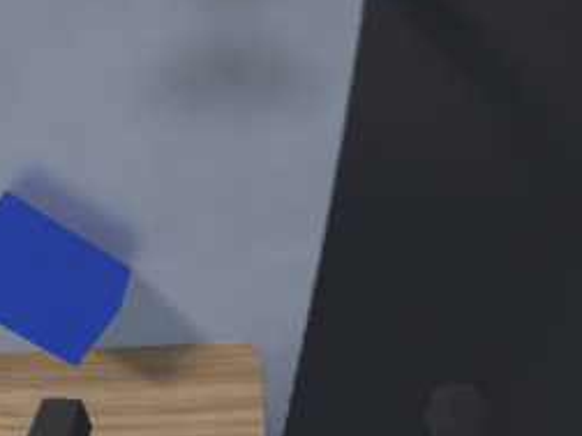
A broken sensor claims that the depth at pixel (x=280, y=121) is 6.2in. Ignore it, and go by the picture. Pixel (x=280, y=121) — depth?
about 8.1in
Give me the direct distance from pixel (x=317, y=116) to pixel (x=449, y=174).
about 42.4in
